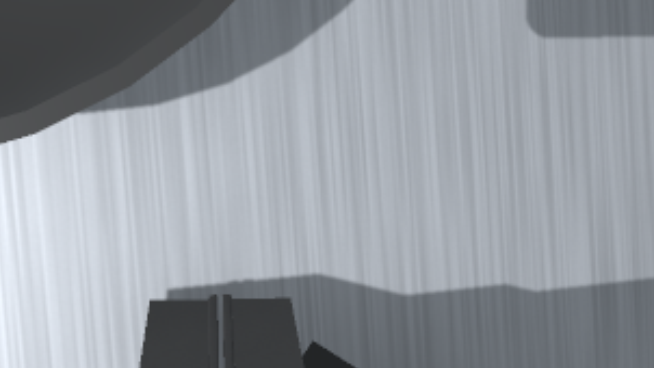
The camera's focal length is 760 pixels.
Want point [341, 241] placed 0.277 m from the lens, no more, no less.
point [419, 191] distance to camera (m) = 0.16
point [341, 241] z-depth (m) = 0.154
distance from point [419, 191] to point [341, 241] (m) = 0.02
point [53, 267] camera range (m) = 0.131
